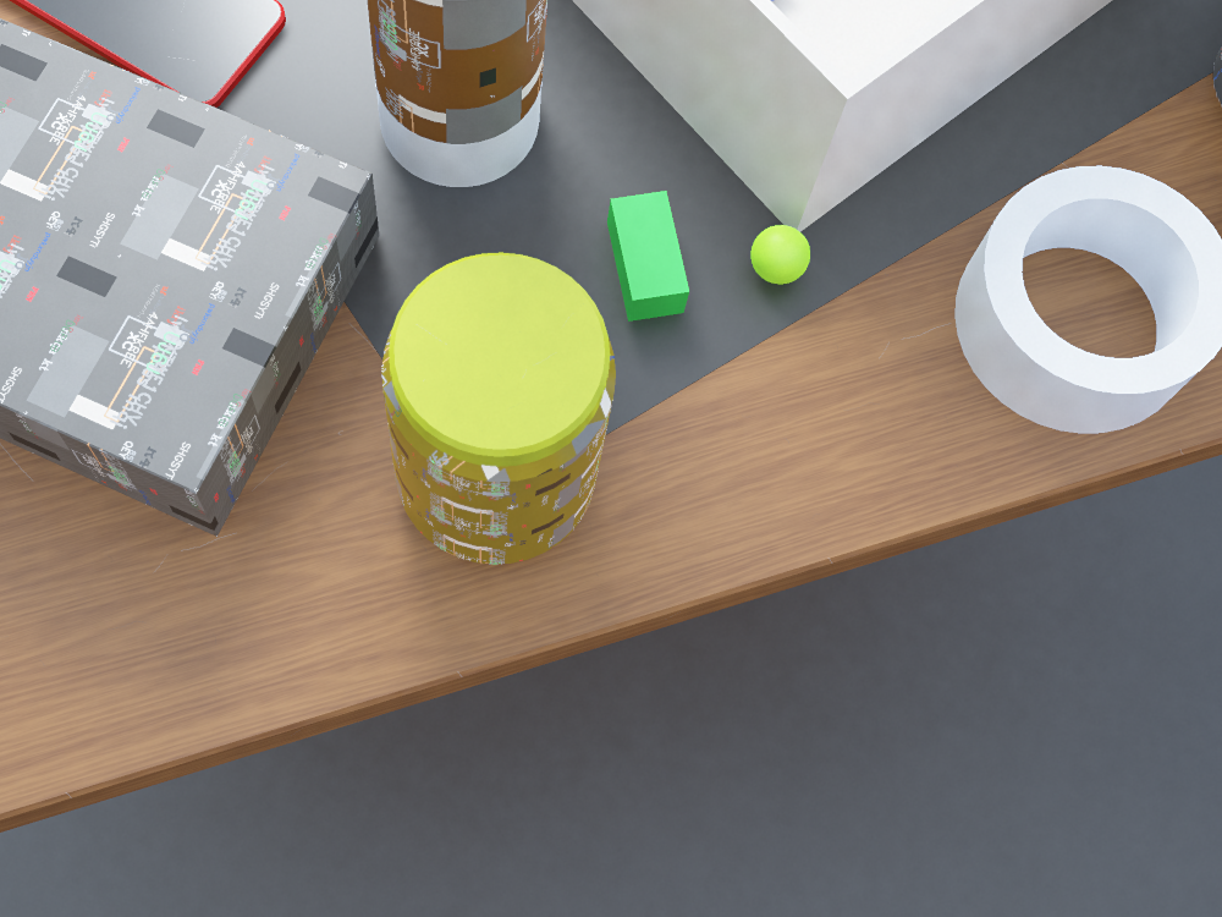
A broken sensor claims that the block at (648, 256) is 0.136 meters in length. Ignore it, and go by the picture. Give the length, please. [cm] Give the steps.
Depth ≈ 76.6 cm
Edge pixels: (635, 196), (660, 315)
Size in the image = sqrt((660 - 635)^2 + (315 - 196)^2) = 122 px
Focal length ≈ 1700 px
Actual size = depth * size in the image / focal length = 76.6 * 122 / 1700 = 5.5 cm
